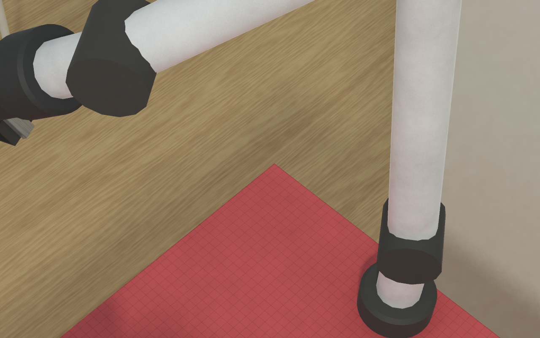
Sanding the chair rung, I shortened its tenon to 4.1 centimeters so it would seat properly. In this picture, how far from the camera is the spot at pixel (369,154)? roughly 209.4 centimeters
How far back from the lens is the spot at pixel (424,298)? roughly 99.6 centimeters
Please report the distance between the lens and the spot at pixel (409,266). roughly 91.4 centimeters
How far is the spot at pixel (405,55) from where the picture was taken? roughly 73.1 centimeters
